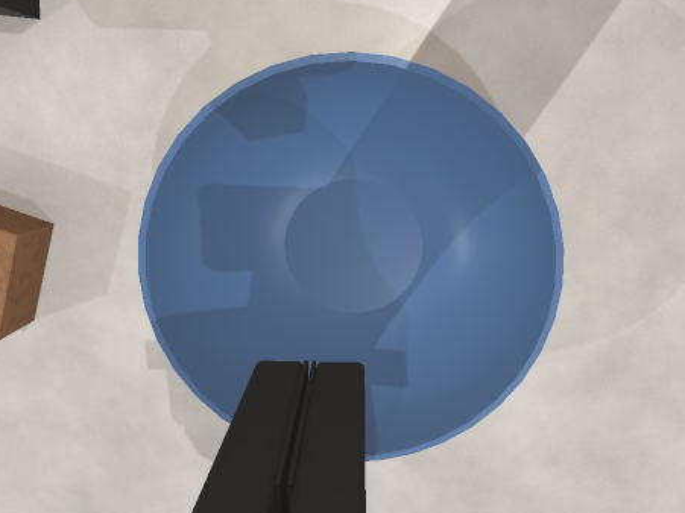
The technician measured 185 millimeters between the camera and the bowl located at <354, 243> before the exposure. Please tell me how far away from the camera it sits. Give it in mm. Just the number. 185
